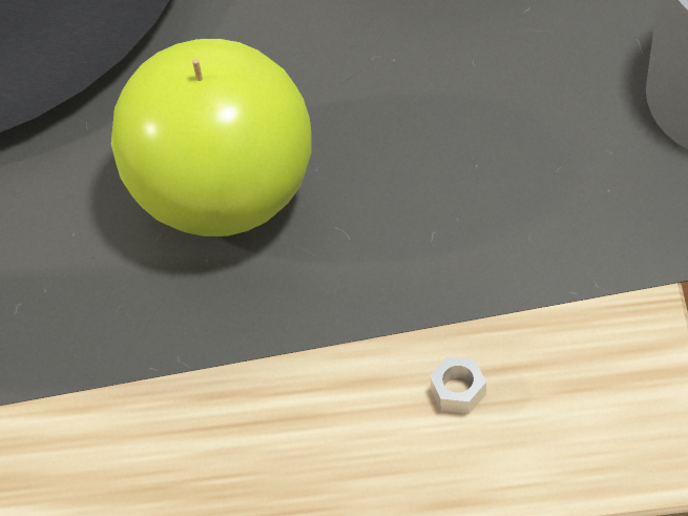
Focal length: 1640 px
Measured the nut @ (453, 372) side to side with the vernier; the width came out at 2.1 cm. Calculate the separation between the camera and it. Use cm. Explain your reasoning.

Real size = 2.1 cm, as given
Opposite edges: (431, 382), (485, 388)
Size in pixels = sqrt((485 - 431)^2 + (388 - 382)^2) = 54 px
Distance = focal length * real size / size in pixels = 1640 * 2.1 / 54 = 63.8 cm
